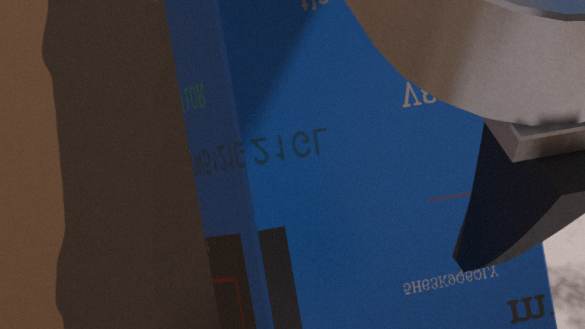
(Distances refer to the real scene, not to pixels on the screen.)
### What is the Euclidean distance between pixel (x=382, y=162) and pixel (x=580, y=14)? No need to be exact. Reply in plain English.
Estimated: 9 cm.

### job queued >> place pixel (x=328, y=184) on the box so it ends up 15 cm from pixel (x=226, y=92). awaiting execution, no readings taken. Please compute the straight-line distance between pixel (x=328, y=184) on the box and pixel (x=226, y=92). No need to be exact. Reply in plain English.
I'd say 3 cm.

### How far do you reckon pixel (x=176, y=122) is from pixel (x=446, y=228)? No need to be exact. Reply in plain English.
About 90 cm apart.

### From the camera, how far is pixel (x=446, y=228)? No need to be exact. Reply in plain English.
Pixel (x=446, y=228) sits about 42 cm away.

